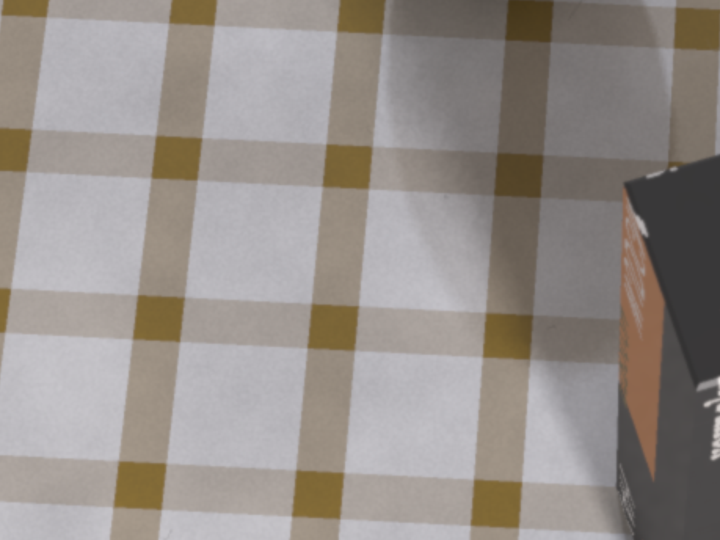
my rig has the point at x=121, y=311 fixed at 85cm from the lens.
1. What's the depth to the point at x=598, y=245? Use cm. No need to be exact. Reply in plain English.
85cm.
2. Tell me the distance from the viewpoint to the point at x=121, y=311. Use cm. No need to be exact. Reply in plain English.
That's 85cm.
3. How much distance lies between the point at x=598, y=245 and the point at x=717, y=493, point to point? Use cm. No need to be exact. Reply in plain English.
It comes to 16cm.
